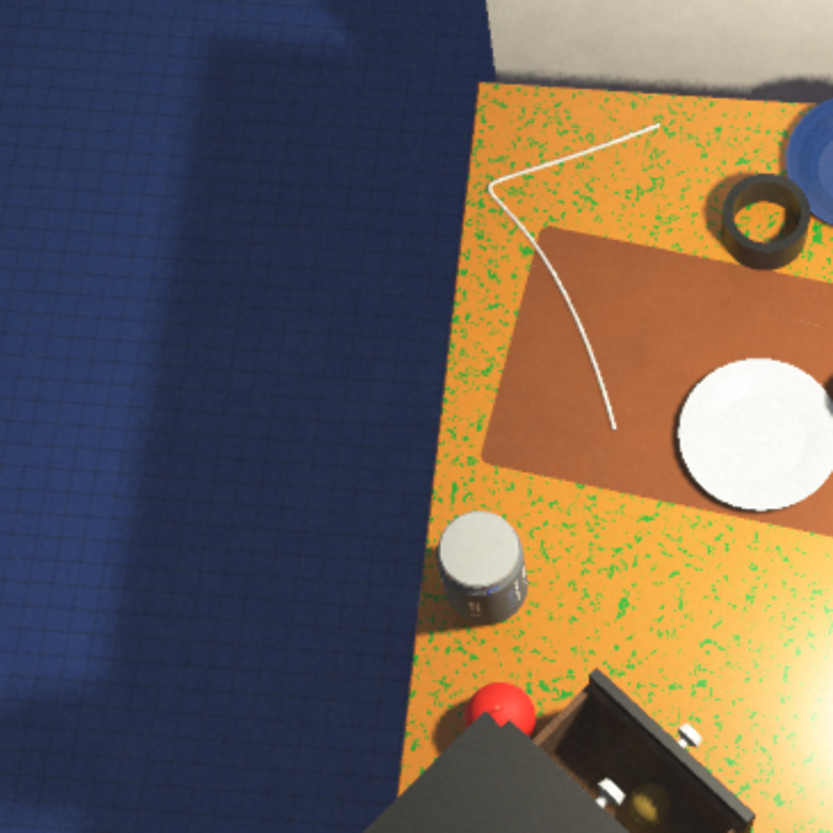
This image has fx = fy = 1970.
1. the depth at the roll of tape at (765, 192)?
The depth is 2.24 metres.
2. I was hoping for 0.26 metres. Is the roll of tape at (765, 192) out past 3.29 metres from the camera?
no
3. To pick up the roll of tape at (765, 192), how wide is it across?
My estimate is 0.1 metres.
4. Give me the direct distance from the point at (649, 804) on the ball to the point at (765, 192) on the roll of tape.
Looks like 0.72 metres.
